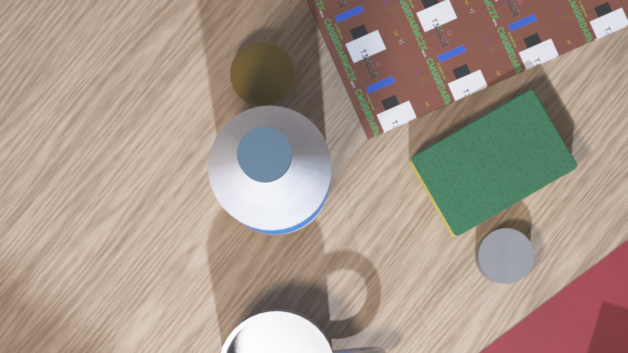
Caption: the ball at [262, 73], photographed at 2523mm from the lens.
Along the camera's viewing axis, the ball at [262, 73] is 2523mm out.
